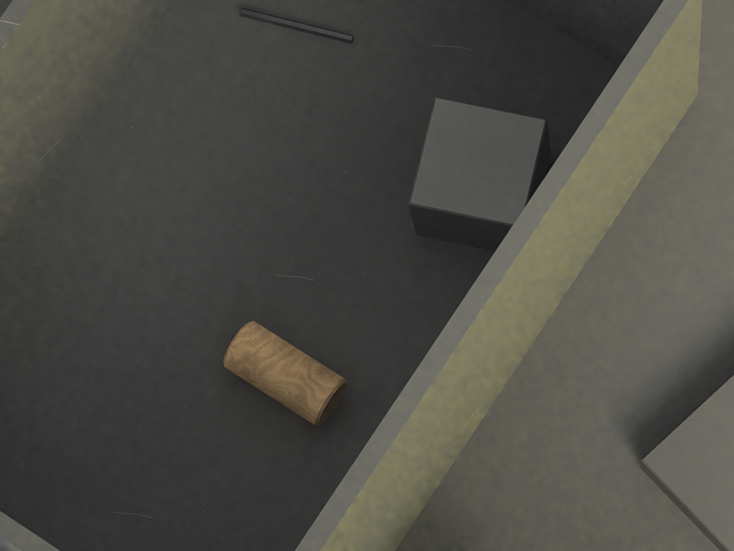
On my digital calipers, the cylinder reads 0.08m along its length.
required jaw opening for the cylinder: 0.04m
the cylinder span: 0.08m
